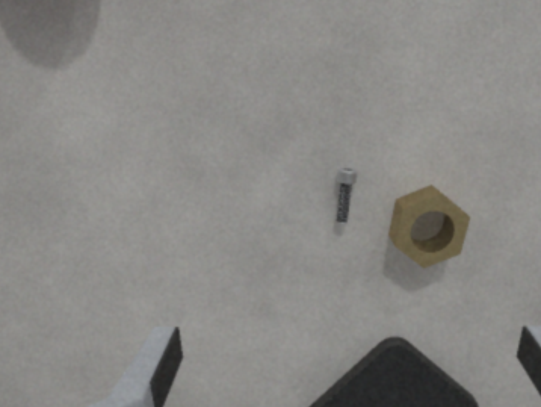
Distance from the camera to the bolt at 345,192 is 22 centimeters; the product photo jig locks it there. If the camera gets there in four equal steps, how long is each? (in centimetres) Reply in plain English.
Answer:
Going by the figure you gave, it's 5.5 centimeters.
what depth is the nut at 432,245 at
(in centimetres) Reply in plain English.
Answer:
The camera is 22.3 centimeters from the nut at 432,245.
